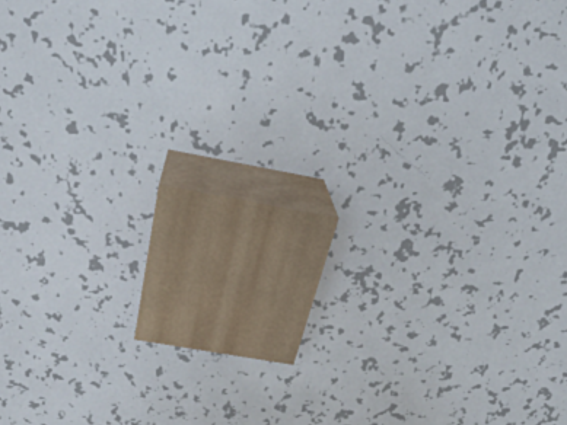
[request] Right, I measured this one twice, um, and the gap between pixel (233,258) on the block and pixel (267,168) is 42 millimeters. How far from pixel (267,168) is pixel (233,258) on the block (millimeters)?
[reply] 42 millimeters.
